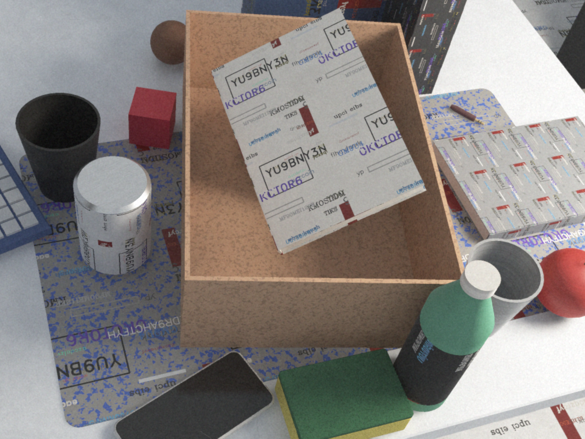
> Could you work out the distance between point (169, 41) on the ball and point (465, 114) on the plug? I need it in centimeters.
40
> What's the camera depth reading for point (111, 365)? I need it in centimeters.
74.7
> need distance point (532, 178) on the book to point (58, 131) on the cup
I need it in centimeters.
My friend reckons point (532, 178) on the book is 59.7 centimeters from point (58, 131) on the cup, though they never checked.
56.6
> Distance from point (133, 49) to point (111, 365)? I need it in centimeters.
46.9
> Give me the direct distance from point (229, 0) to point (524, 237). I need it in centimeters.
54
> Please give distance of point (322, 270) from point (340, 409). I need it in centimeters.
17.8
